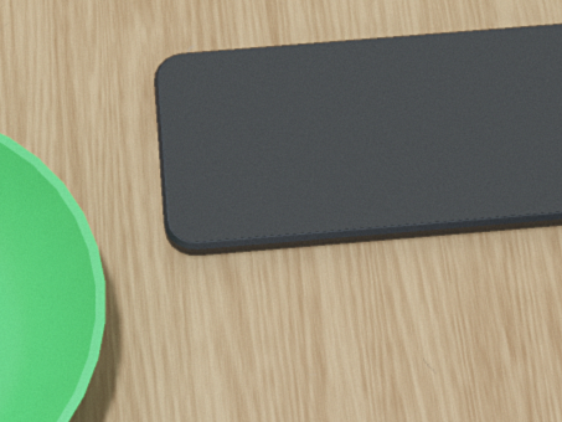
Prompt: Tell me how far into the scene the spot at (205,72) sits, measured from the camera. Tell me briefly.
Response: Along the camera's viewing axis, the spot at (205,72) is 26.6 inches out.

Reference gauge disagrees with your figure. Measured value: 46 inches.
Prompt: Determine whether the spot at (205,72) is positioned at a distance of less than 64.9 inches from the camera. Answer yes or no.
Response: Yes.

